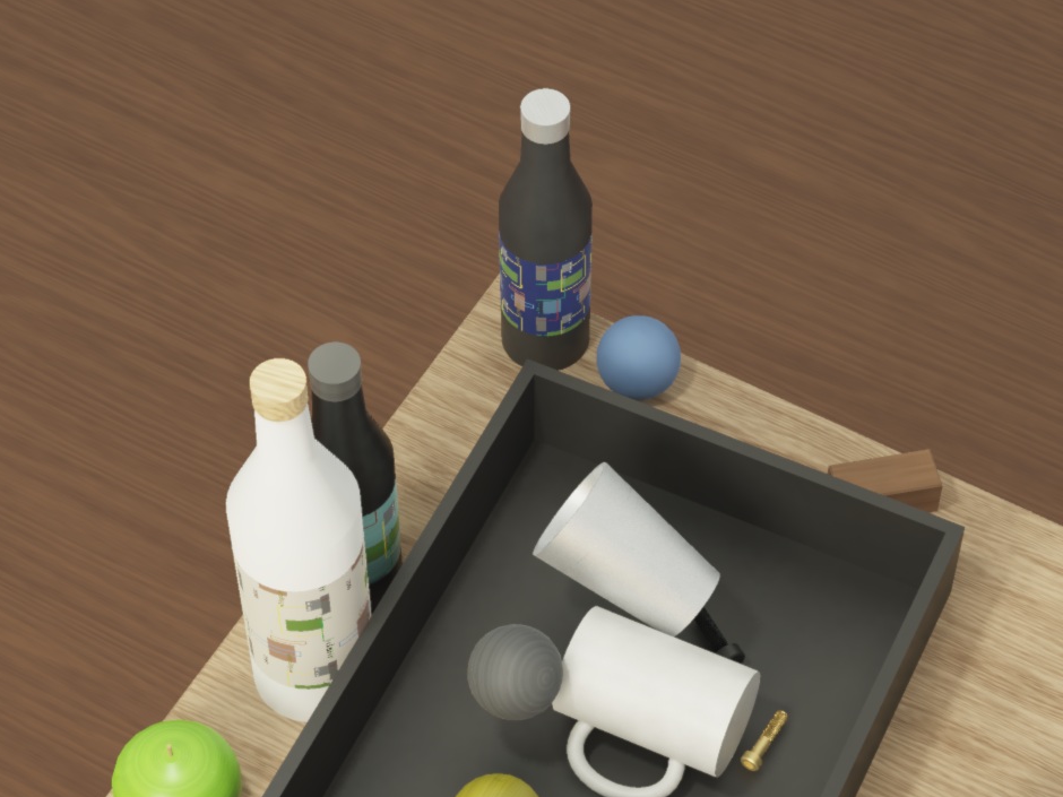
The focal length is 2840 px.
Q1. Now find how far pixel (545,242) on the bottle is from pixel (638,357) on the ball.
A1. 0.4 feet

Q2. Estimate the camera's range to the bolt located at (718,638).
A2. 5.8 feet

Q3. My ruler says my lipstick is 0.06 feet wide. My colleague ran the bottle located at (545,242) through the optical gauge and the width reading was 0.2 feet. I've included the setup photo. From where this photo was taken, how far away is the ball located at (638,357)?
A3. 6.4 feet

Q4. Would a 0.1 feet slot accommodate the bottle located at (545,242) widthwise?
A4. No

